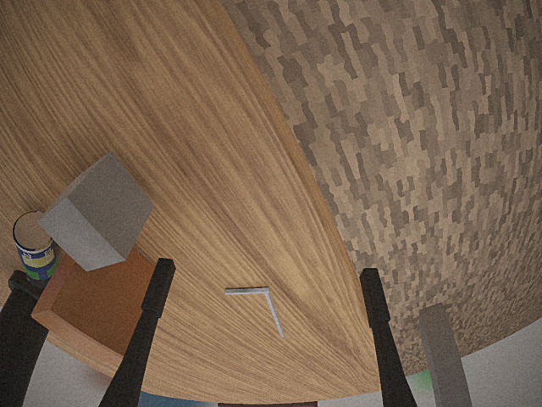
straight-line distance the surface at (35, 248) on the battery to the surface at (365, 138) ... 90.2cm
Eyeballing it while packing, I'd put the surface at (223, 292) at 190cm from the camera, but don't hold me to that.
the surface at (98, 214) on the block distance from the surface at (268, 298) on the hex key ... 11.8cm
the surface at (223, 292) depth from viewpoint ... 17.2cm
